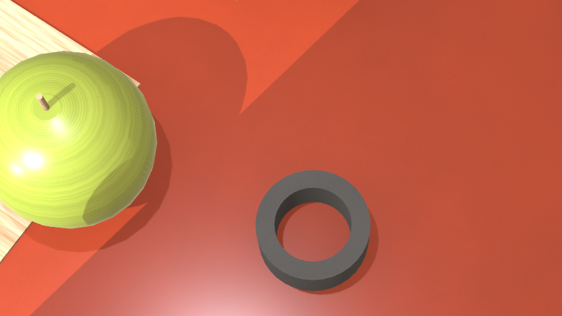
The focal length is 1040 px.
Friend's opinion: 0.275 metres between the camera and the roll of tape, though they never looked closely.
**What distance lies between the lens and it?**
0.44 metres

